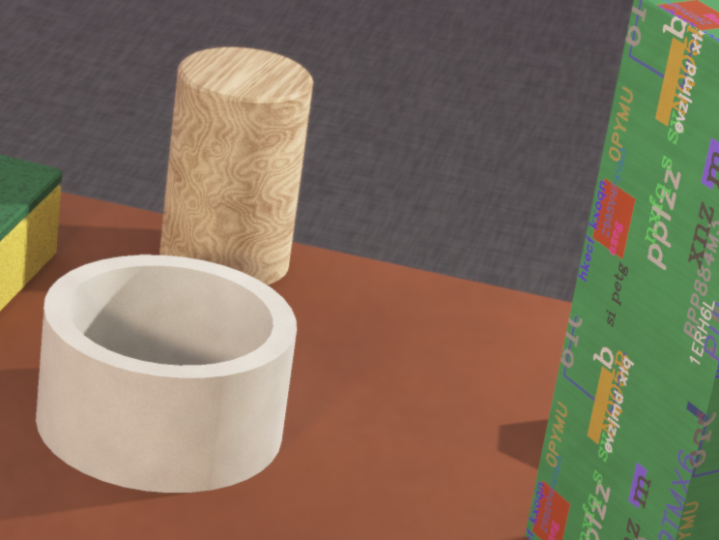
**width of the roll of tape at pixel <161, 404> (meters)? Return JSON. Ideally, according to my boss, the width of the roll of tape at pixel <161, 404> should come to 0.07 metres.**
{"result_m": 0.09}

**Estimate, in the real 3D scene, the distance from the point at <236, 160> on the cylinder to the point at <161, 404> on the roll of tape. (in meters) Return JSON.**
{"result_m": 0.163}

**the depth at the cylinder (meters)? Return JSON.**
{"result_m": 0.937}

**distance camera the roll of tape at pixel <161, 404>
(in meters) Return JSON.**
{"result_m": 0.811}

